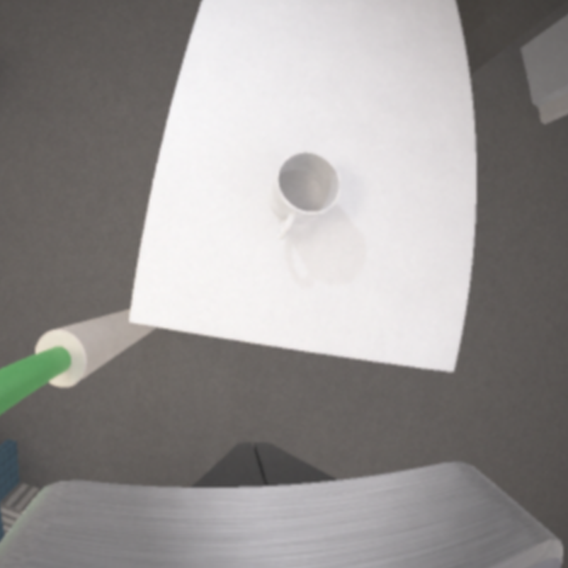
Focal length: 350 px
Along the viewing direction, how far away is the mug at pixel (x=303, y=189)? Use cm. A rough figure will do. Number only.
52

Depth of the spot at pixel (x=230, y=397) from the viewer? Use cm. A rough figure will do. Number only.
143

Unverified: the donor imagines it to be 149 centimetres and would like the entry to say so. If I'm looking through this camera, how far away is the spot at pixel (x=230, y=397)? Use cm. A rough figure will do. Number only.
143

